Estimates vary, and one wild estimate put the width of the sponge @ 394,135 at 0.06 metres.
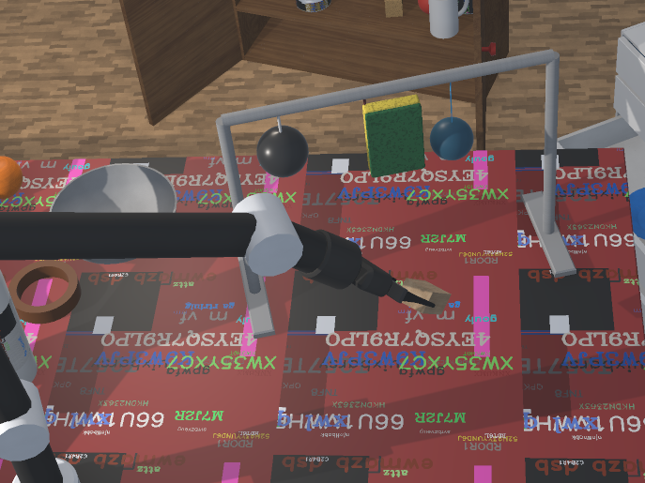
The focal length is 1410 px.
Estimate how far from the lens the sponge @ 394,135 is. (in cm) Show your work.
True size ~ 7.4 cm
Endpoints: (365, 139), (423, 133)
Apparent size = sqrt((423 - 365)**2 + (139 - 133)**2) = 58 px
Depth = focal length * true size / apparent size = 1410 * 7.4 / 58 = 179.9 cm
